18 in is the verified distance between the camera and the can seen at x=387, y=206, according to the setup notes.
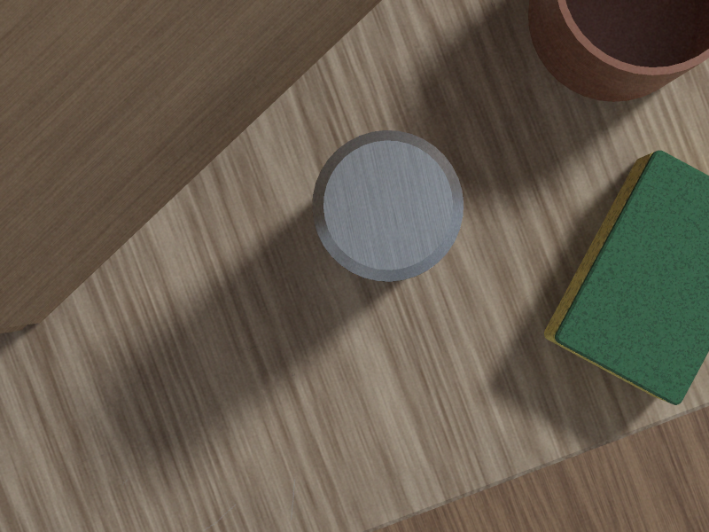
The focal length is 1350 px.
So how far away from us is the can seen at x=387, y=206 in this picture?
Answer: 18 in
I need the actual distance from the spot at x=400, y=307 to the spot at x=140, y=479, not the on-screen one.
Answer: about 5.3 in
